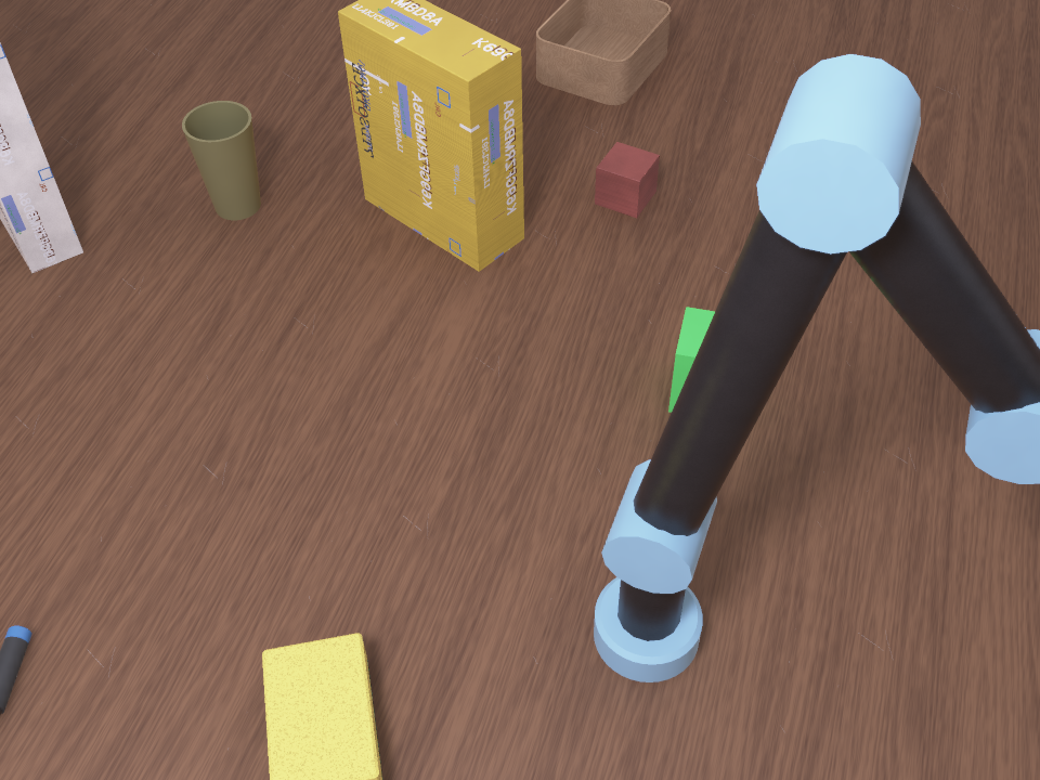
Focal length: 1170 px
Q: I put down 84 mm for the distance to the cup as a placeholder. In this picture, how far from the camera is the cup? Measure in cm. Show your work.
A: Actual span ≈ 11.8 cm
Edge pixels: (214, 101), (227, 219)
Apparent span = √((227 - 214)² + (219 - 101)²) = 119 px
Distance = focal length × actual span / apparent span = 1170 × 11.8 / 119 = 116.0 cm
